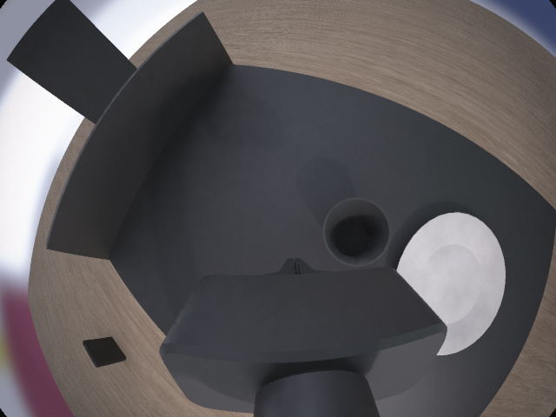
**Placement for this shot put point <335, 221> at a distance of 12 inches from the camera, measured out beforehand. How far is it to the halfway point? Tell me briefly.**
That would be 6 inches.

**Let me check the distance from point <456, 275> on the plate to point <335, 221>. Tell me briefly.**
Point <456, 275> on the plate and point <335, 221> are 9.7 inches apart.

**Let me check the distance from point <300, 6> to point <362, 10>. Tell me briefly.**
Straight-line distance, point <300, 6> to point <362, 10>: 28.7 inches.

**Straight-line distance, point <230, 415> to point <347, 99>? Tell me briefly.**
The straight-line distance between point <230, 415> and point <347, 99> is 61.7 inches.

